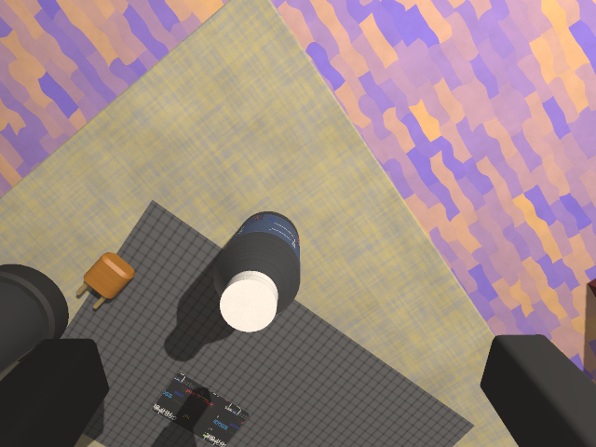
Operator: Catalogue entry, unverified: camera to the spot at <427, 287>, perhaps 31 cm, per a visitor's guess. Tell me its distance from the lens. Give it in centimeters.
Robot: 30
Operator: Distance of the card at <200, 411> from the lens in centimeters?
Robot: 32.8
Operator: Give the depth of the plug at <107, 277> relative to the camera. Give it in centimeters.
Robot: 27.6
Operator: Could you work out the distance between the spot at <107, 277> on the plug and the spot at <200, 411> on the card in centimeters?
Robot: 16.8
